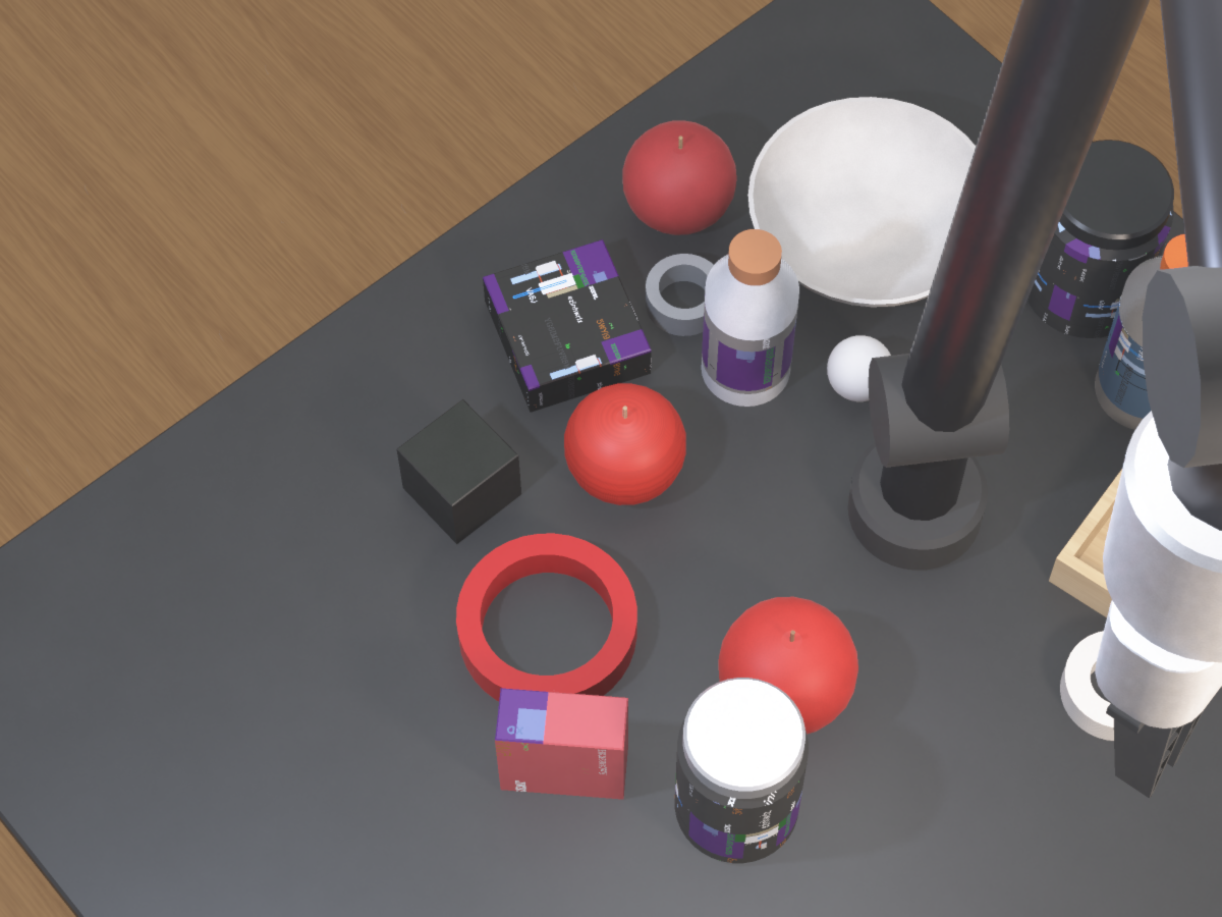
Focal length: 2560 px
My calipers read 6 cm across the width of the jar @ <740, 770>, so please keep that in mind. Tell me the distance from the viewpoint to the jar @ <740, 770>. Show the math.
Real size ~ 6.0 cm, as given
Opposite edges: (677, 766), (805, 774)
Size in the image = sqrt((805 - 677)**2 + (774 - 766)**2) = 128 px
Distance = focal length * real size / size in the image = 2560 * 6.0 / 128 = 120.0 cm
